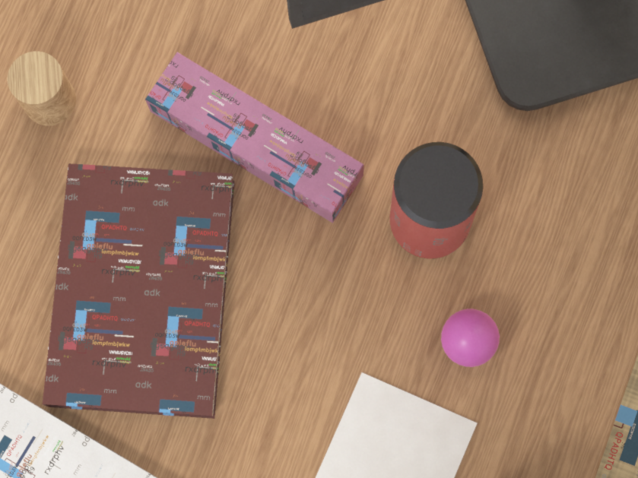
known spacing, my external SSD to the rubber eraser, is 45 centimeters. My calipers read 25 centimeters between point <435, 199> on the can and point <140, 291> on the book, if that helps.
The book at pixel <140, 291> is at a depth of 116 centimeters.
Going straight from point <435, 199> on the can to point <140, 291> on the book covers 25 centimeters.
